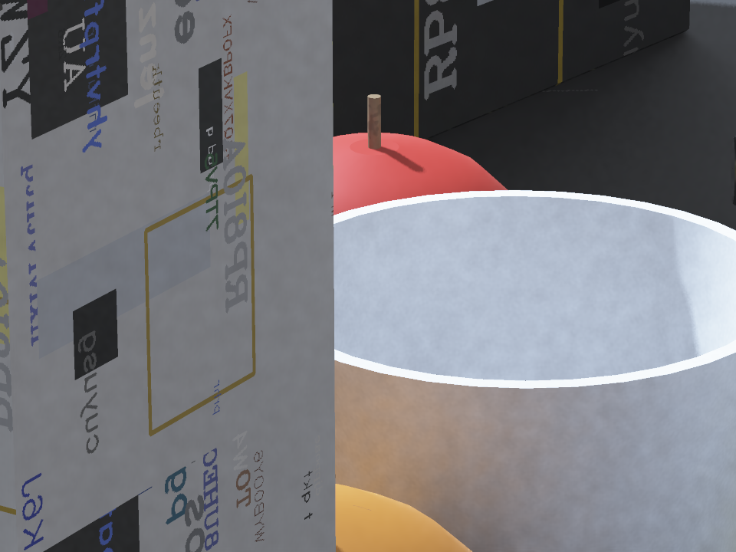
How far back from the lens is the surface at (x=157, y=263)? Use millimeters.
Relative to the camera, the surface at (x=157, y=263) sits at a depth of 468 mm.
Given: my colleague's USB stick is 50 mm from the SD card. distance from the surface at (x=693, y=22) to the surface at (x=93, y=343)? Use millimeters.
The segment joining the surface at (x=693, y=22) and the surface at (x=93, y=343) has a length of 606 mm.
